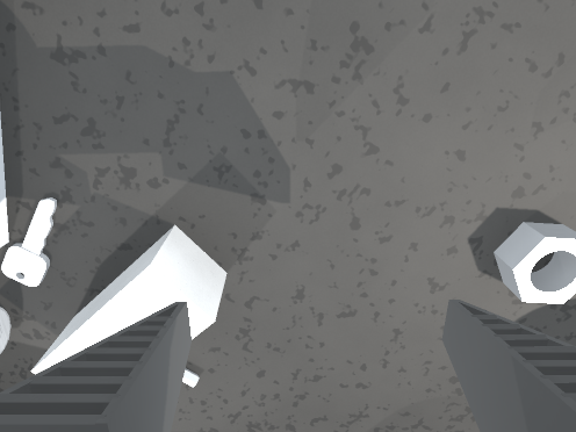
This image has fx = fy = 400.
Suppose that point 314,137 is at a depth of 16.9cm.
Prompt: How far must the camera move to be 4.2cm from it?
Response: 12.7cm

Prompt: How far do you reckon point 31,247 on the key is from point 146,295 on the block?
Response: 7.4cm

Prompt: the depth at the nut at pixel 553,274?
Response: 18.7cm

